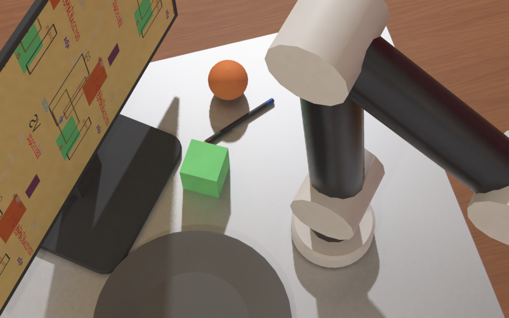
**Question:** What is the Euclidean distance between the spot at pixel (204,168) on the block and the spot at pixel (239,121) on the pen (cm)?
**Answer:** 11.4

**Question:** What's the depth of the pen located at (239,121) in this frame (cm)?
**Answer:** 125.5

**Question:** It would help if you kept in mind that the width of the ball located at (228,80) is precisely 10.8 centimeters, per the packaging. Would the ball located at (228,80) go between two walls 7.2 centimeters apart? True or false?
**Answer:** false

